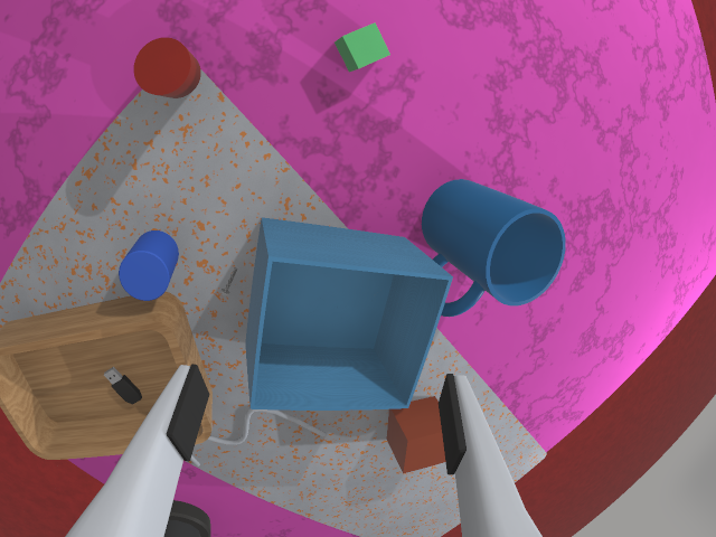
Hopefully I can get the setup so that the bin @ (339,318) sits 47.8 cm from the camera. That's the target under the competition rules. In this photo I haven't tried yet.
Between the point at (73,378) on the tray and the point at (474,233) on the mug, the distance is 34.9 cm.
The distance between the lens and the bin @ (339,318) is 32.7 cm.
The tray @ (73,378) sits 27.8 cm from the camera.
